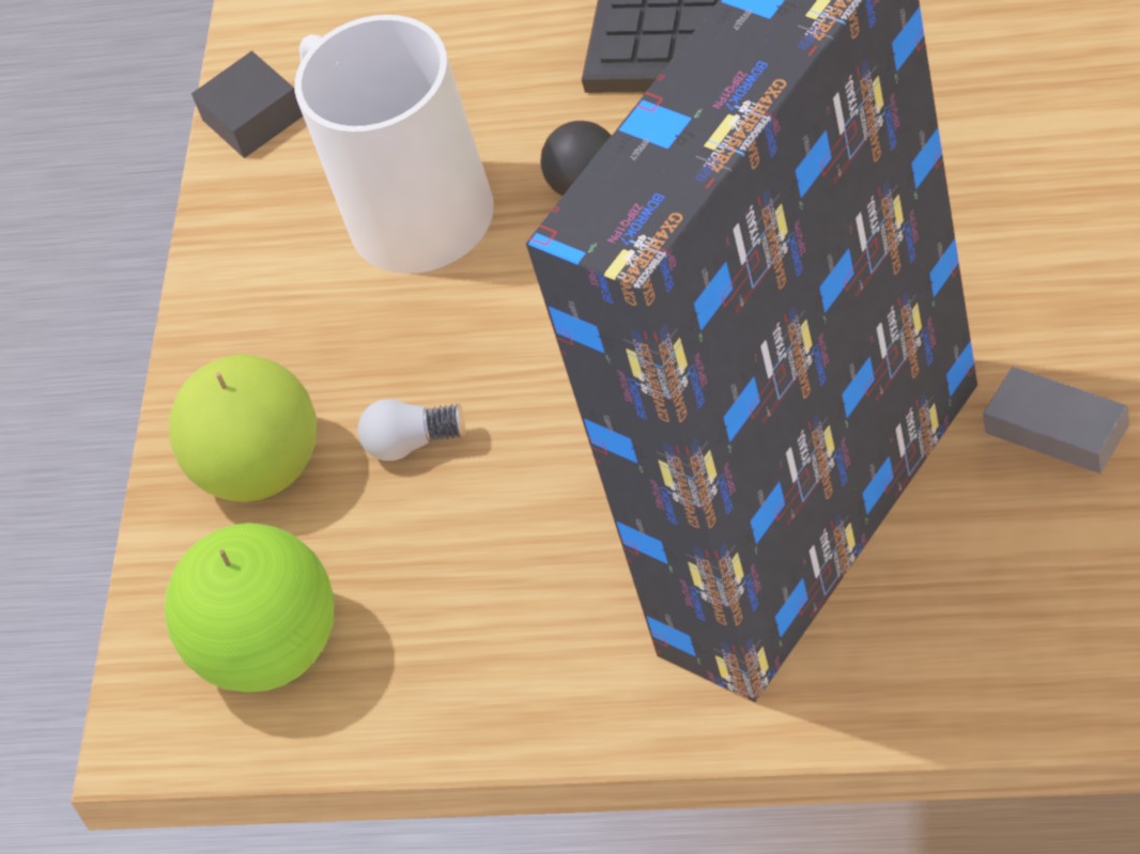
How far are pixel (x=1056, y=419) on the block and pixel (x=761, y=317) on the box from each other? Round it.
approximately 0.2 metres
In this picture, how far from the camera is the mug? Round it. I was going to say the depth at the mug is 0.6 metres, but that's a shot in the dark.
approximately 1.5 metres
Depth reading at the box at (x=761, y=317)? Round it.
approximately 1.3 metres
